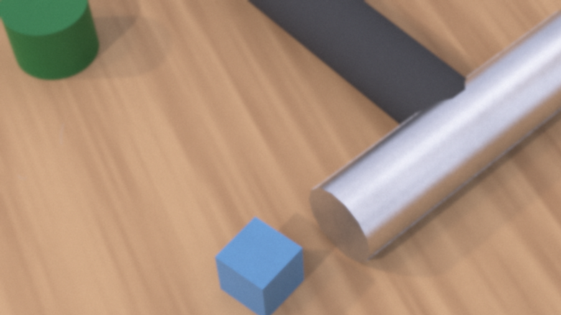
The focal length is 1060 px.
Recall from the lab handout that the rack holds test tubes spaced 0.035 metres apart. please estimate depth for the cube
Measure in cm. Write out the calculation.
Actual size ≈ 2.5 cm
Endpoints: (227, 244), (293, 290)
Apparent size = √((293 − 227)² + (290 − 244)²) = 80 px
Distance from the camera = focal length × actual size / apparent size = 1060 × 2.5 / 80 = 33.1 cm
